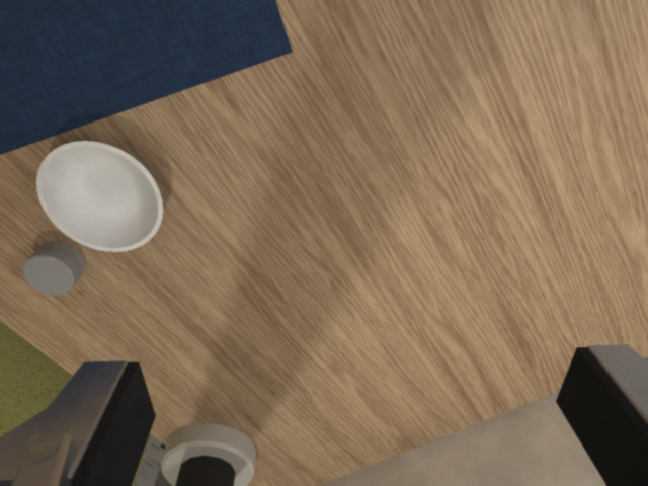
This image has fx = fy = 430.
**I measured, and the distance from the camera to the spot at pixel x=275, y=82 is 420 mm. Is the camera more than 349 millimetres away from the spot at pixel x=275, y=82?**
Yep.

